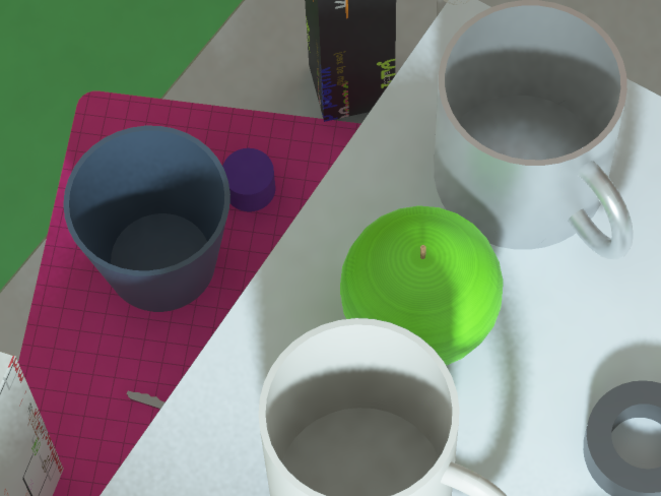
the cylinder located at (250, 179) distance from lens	47.6 in.
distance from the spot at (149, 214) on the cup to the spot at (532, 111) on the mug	10.2 in.
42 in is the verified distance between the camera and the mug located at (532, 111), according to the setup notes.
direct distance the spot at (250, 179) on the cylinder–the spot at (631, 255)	10.2 in.
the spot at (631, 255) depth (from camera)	40.8 in.
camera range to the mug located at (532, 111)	42 in.
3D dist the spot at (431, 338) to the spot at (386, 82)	11.3 in.
